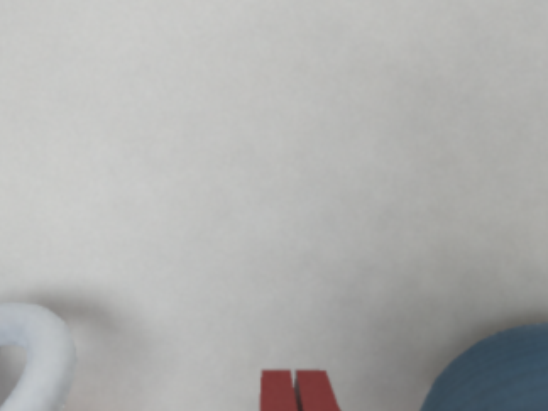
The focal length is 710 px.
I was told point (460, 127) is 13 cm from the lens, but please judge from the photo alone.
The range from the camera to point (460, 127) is 16 cm.
